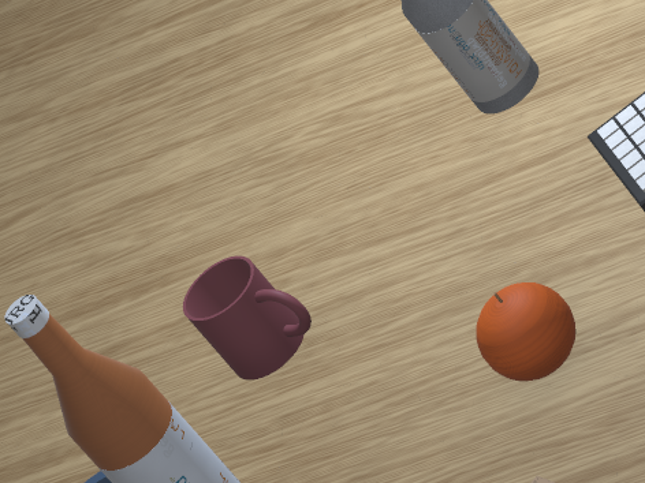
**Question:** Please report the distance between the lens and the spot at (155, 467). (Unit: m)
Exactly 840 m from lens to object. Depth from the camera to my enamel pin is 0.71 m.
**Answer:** I think there's been a mix-up: it looks like 3.72 m, not 840 m.

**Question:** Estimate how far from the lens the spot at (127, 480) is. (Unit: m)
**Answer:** 3.73 m

